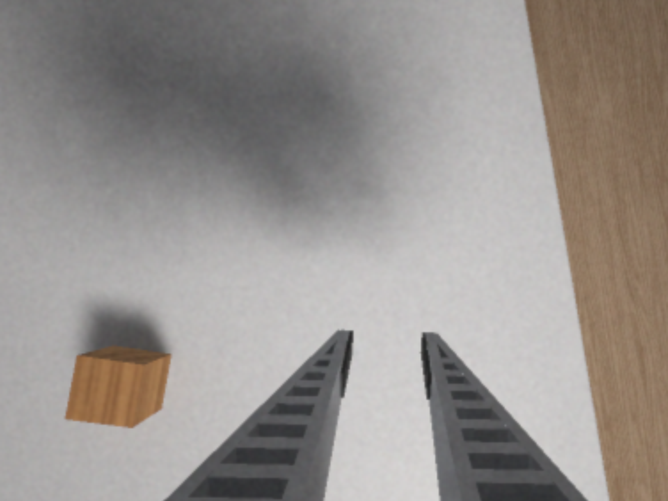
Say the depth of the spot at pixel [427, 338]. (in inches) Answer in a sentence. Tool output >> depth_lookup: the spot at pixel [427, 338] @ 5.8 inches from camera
Seen from the camera, the spot at pixel [427, 338] lies at a depth of 5.8 inches.
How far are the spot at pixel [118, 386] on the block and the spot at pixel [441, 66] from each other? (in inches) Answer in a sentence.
As the crow flies, the spot at pixel [118, 386] on the block to the spot at pixel [441, 66] is 8.9 inches.
